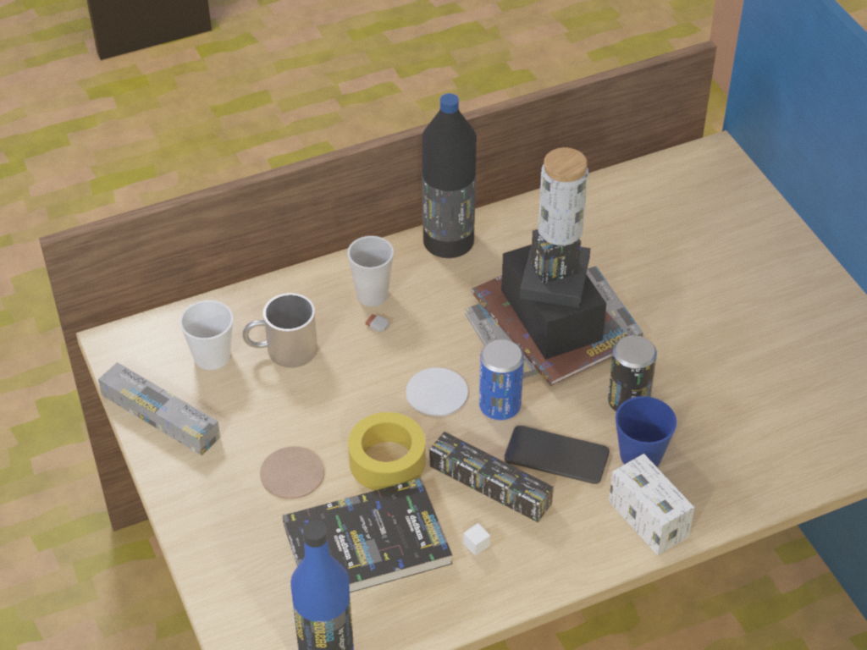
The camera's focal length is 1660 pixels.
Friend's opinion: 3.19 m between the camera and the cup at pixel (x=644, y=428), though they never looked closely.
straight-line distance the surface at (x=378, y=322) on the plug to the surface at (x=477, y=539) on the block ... 0.46 m
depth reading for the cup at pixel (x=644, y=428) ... 2.52 m
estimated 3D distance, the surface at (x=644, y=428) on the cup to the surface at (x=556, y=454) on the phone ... 0.14 m
